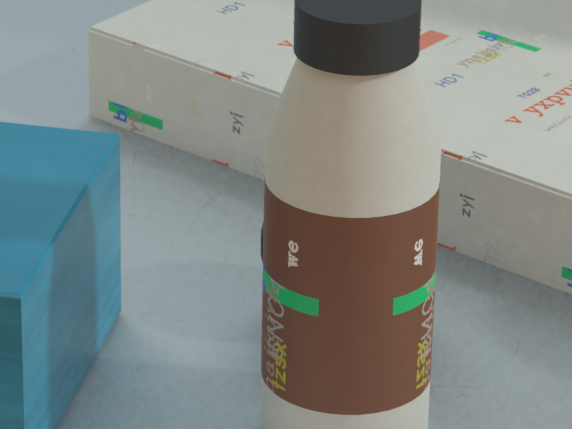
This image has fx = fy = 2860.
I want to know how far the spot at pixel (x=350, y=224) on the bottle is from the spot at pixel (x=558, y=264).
129 mm
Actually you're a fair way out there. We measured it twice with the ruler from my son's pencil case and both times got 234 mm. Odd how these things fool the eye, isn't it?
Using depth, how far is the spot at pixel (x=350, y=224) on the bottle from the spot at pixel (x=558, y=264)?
234 mm
